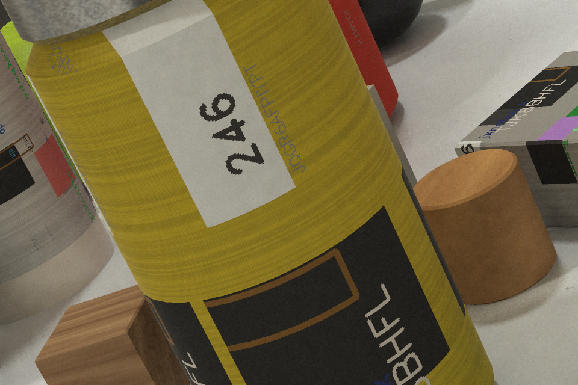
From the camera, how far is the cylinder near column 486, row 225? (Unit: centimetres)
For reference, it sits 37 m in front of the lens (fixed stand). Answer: Roughly 37.4 cm. The 37 m figure must have the wrong number or unit.
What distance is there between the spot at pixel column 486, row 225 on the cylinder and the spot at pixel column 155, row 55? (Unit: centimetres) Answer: Looks like 12.3 cm.
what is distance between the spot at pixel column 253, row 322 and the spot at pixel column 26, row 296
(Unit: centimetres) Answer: Looks like 23 cm.
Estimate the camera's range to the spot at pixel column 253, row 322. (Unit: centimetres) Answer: 30.3 cm or so.
